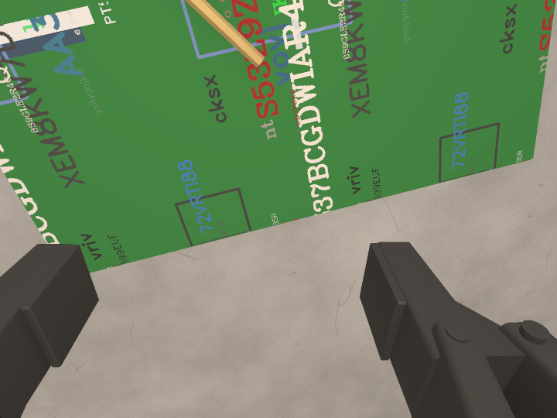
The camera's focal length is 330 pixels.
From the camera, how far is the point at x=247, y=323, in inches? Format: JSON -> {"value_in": 7.6}
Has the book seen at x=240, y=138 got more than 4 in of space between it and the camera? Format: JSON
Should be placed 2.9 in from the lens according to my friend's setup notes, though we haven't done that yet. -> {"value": true}
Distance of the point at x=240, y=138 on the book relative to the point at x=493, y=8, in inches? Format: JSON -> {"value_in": 4.3}
